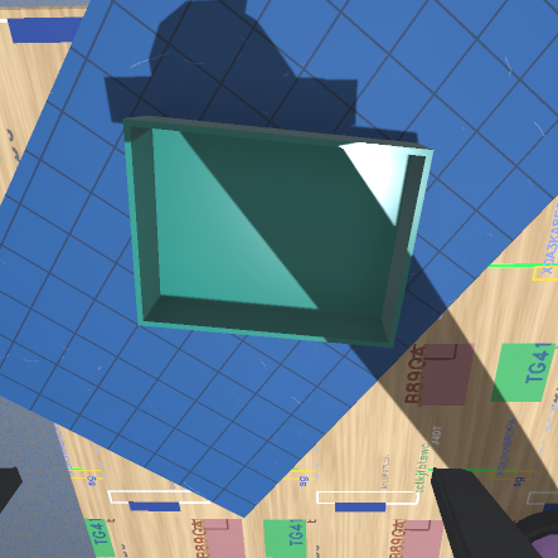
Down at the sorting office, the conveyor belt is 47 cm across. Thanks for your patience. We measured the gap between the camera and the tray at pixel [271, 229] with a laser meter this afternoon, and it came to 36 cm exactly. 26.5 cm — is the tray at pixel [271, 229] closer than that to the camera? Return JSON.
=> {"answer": false}
